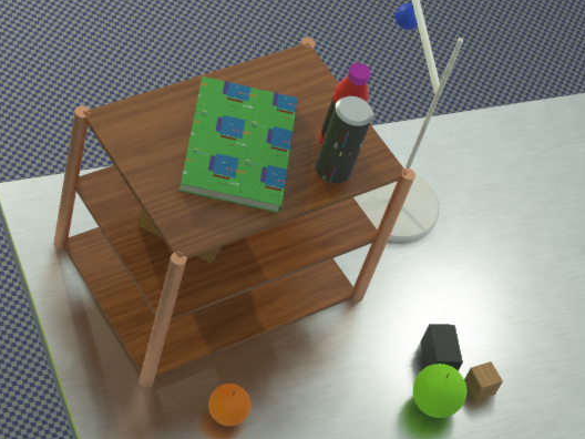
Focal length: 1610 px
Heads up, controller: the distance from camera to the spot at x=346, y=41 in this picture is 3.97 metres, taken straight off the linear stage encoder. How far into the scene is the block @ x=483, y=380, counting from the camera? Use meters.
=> approx. 2.56 metres
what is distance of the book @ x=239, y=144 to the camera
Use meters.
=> approx. 2.36 metres
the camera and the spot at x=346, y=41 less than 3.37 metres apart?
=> no
